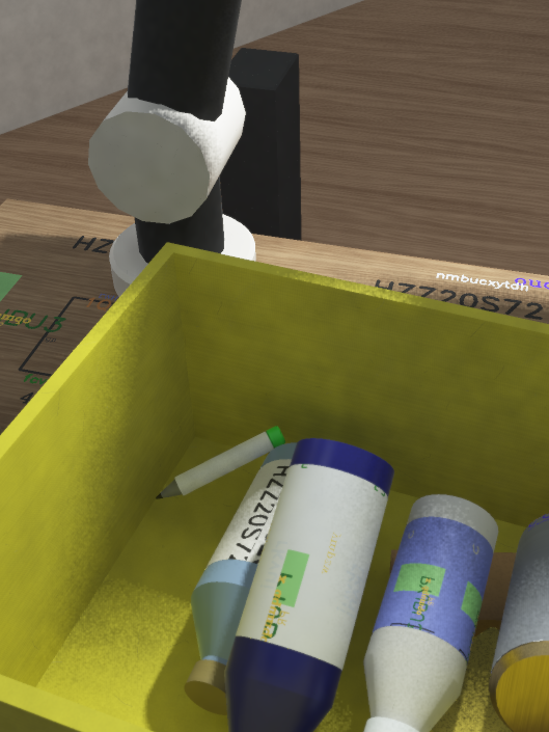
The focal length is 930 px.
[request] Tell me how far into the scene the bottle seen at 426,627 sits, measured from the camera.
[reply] 46.5 centimeters
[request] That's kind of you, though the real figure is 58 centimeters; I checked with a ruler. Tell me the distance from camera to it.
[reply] 58 centimeters
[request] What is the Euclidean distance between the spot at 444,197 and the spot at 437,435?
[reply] 260 centimeters
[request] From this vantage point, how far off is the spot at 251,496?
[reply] 71.9 centimeters
